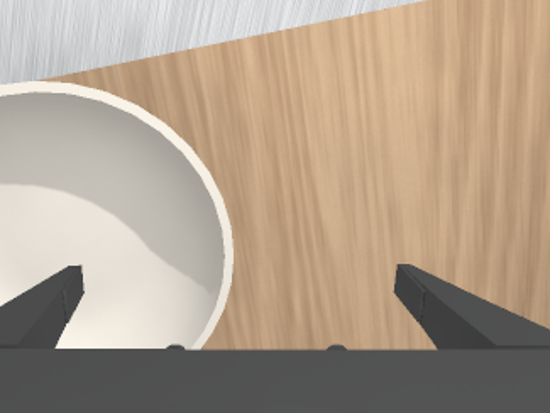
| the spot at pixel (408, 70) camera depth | 183 mm |
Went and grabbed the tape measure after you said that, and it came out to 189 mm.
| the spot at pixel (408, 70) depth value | 189 mm |
